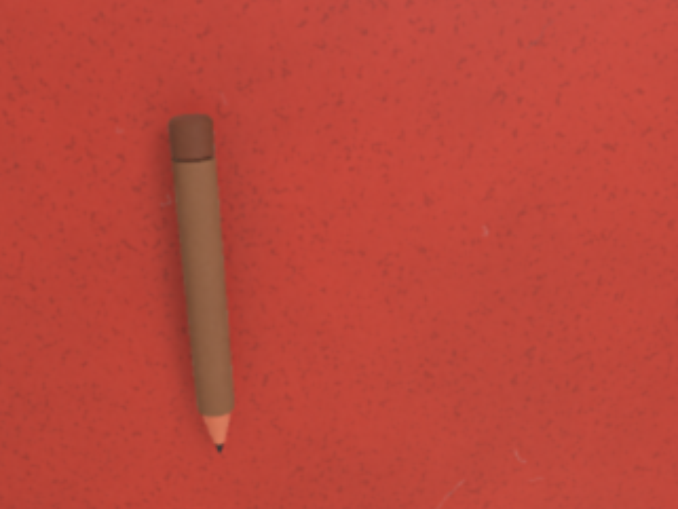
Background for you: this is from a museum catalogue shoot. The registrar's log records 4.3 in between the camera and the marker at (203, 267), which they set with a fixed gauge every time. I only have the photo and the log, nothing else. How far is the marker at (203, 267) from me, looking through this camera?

4.3 in

